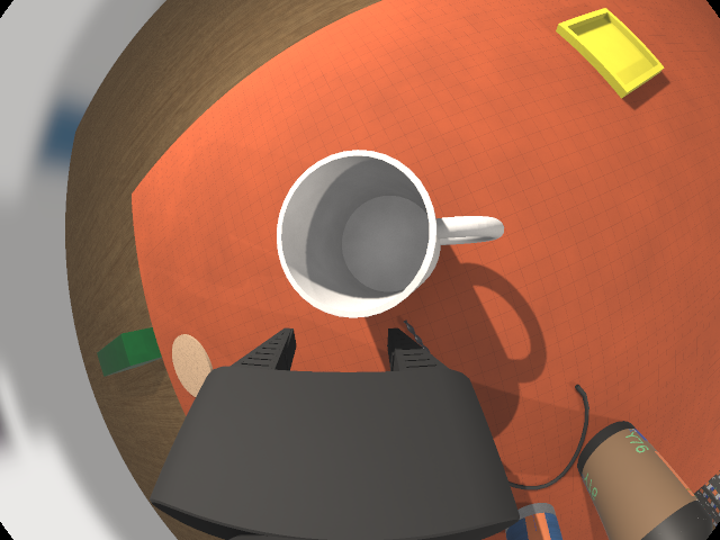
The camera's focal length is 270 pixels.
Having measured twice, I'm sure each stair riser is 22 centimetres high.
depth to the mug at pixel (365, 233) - 21 centimetres
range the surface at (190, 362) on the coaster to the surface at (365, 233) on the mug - 27 centimetres
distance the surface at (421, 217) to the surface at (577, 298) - 14 centimetres
